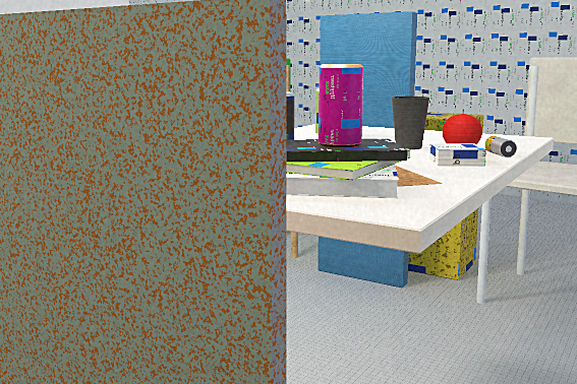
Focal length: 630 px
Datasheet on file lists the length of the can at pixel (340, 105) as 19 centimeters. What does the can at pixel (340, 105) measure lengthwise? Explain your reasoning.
Physical span ≈ 19.0 cm (from the question)
No estimate is needed, so the answer is 19.0 cm.
